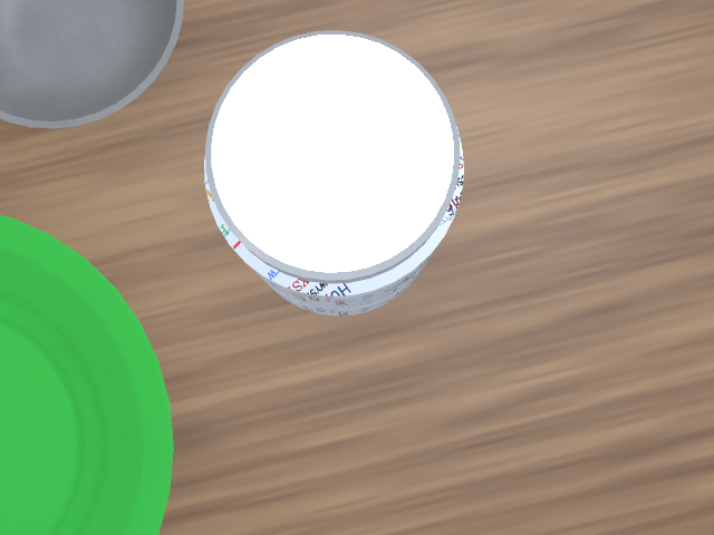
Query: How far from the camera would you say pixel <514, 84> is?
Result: 40.6 centimetres.
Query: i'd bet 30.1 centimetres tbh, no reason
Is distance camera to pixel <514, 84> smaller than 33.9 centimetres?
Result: No.
